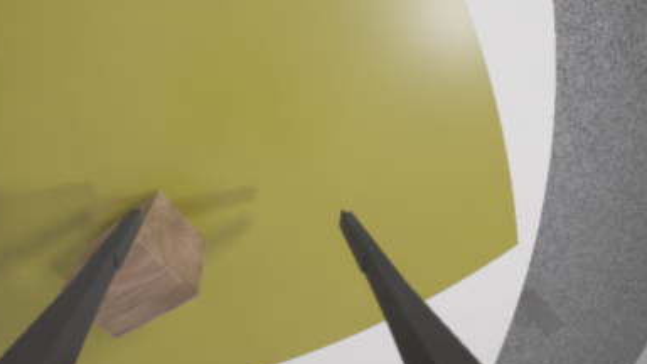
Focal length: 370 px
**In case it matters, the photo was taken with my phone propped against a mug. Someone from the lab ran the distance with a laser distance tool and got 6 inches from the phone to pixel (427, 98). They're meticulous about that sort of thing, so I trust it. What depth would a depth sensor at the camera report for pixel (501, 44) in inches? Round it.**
The camera is separated from pixel (501, 44) by 6 inches.

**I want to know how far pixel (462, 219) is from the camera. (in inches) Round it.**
Pixel (462, 219) sits 7 inches from the camera.

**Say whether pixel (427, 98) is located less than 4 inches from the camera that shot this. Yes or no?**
No

